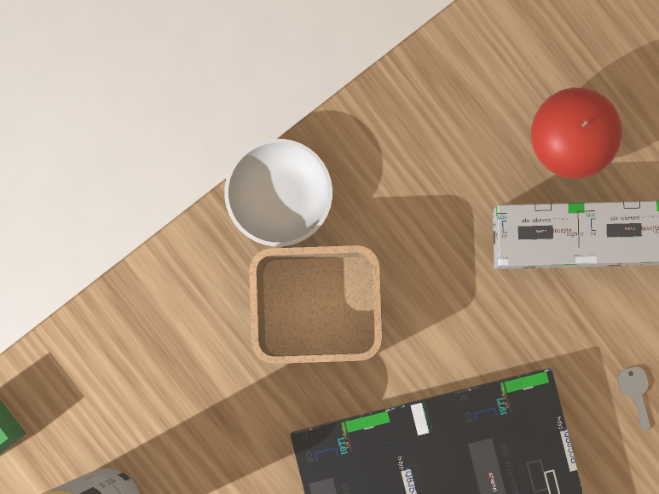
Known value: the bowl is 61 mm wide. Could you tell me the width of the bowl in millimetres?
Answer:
61
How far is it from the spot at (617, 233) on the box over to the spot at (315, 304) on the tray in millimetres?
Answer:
177
